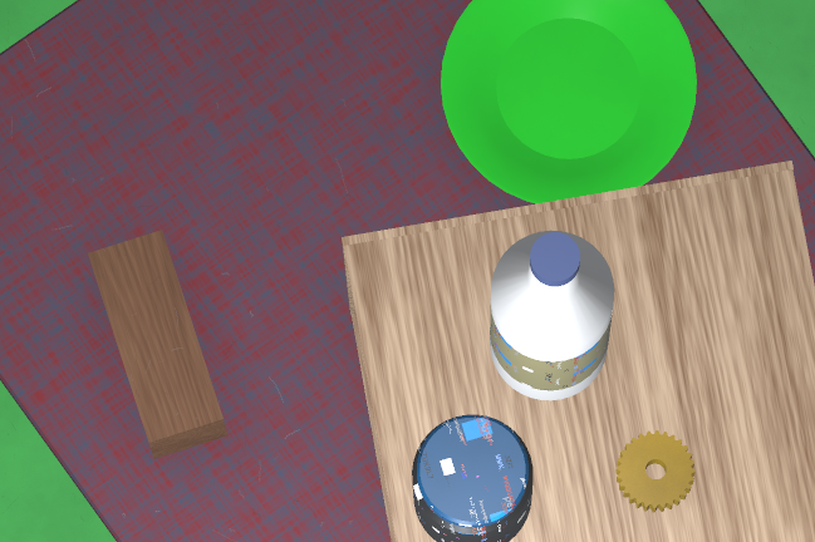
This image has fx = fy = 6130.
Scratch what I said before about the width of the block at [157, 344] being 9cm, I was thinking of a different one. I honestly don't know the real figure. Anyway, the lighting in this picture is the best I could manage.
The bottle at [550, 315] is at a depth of 373cm.
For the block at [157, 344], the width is 5cm.
